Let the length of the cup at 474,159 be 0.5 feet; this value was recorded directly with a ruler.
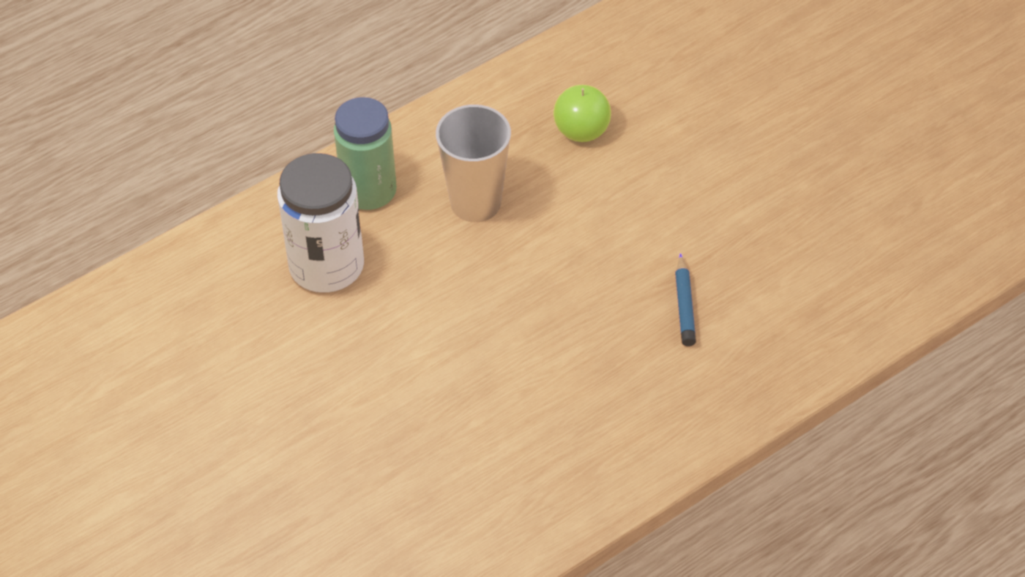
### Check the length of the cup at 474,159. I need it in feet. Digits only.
0.5

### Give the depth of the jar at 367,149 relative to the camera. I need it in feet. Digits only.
8.8

